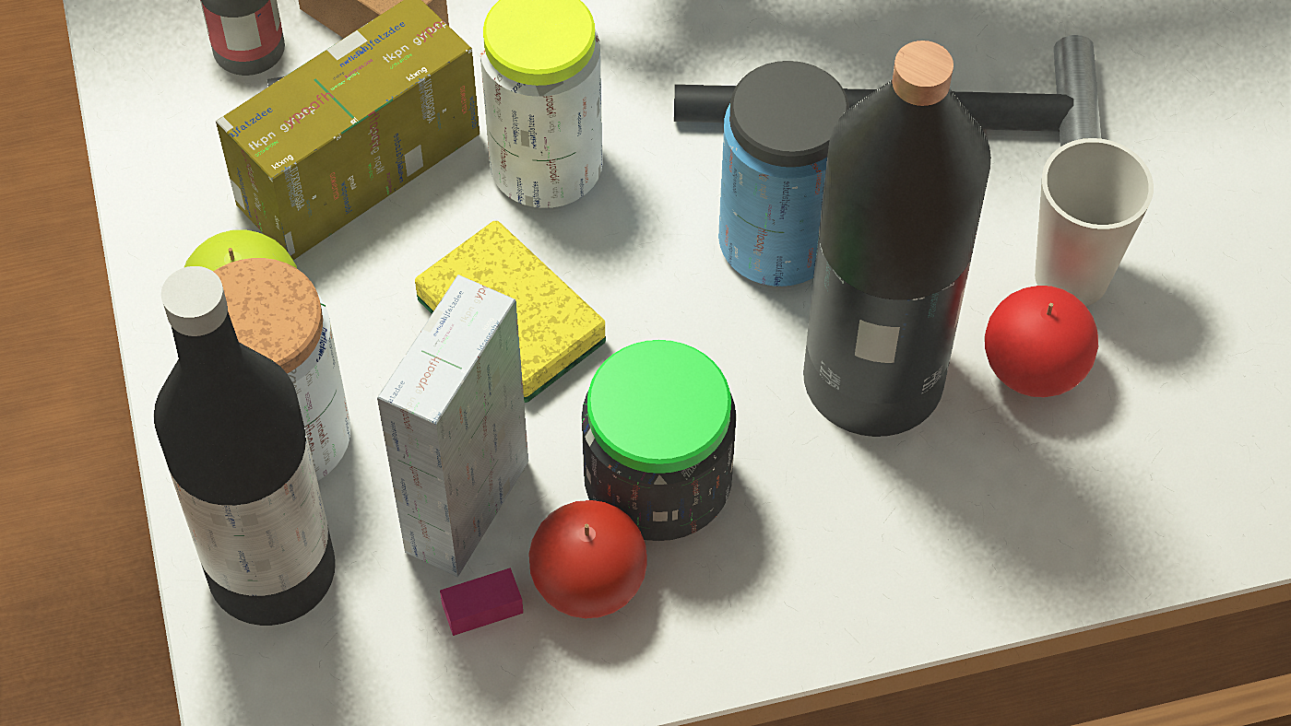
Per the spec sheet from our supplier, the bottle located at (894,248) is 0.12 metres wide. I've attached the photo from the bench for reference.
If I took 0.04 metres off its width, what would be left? 0.08 metres
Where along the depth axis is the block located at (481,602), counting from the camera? 1.97 metres
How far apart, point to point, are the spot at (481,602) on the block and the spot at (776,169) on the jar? 0.43 metres
